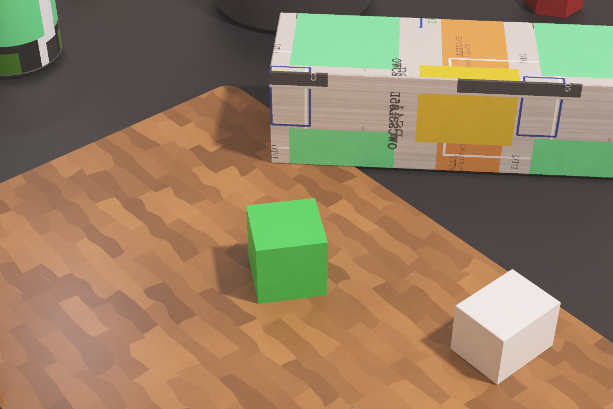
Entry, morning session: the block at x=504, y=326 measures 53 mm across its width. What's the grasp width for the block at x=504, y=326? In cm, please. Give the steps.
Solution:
Actual span ≈ 5.3 cm (your figure)
Answer: 5.3 cm
